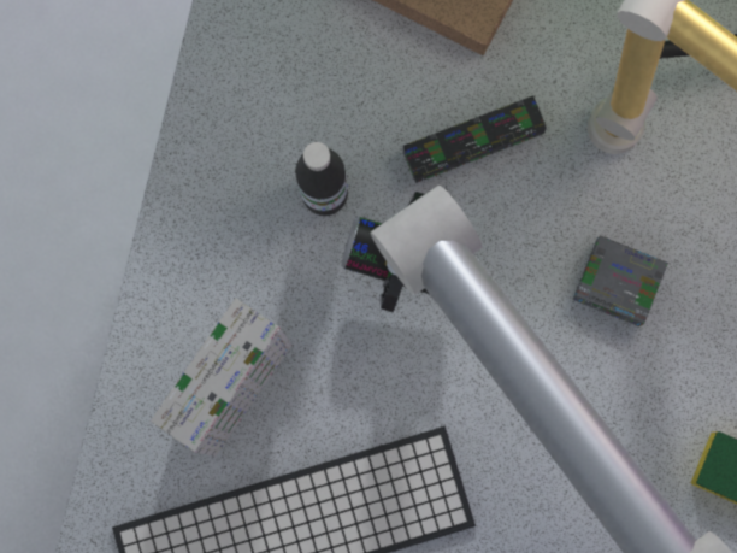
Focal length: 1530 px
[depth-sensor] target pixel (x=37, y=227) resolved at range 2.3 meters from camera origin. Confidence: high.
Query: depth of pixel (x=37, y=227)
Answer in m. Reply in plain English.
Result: It's 2.3 meters.
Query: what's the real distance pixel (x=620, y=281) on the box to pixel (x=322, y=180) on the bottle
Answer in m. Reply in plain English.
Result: It comes to 0.3 meters.
